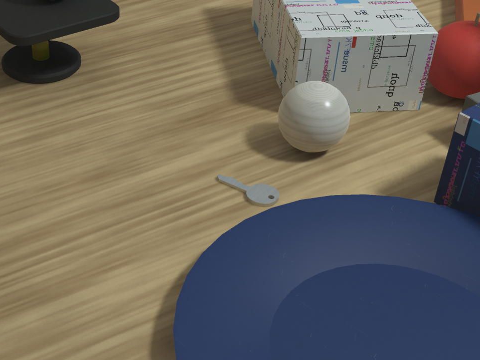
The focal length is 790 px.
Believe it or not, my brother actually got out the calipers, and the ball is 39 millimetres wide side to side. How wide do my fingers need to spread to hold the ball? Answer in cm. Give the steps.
Actual size ≈ 3.9 cm (your figure)
Answer: 3.9 cm
